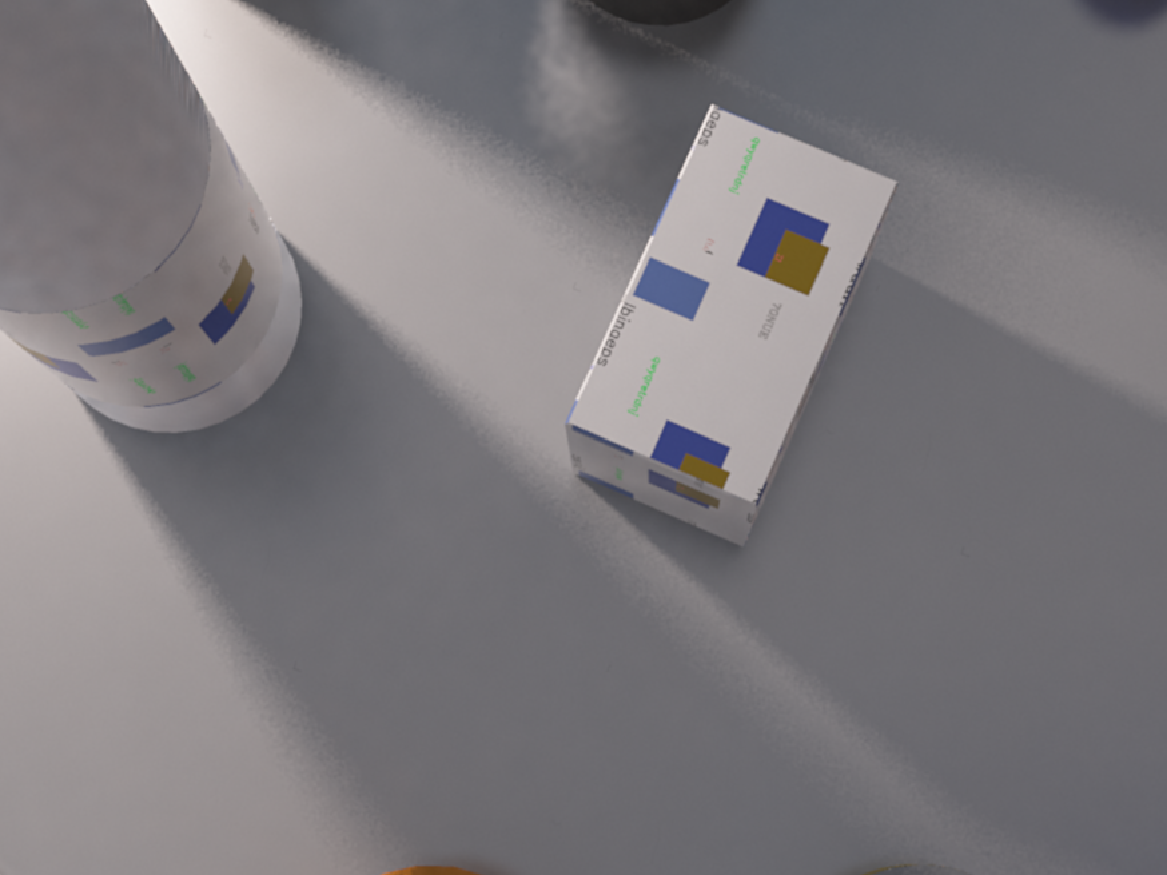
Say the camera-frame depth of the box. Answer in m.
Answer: Approx. 0.63 m.
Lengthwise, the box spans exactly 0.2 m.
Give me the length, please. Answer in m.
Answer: 0.2 m.
